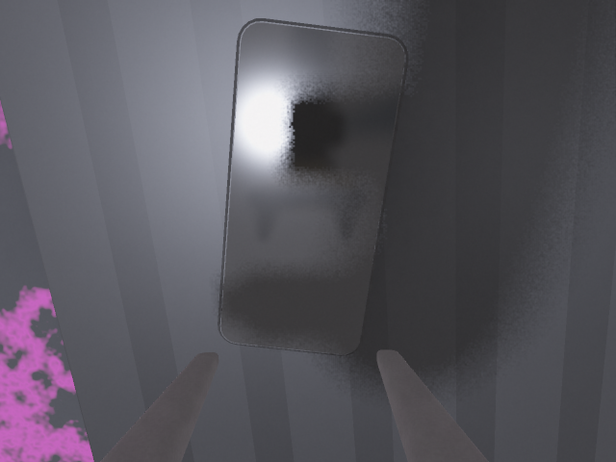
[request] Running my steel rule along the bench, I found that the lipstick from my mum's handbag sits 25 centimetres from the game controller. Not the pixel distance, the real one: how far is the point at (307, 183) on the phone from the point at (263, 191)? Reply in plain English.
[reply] Looks like 2 centimetres.
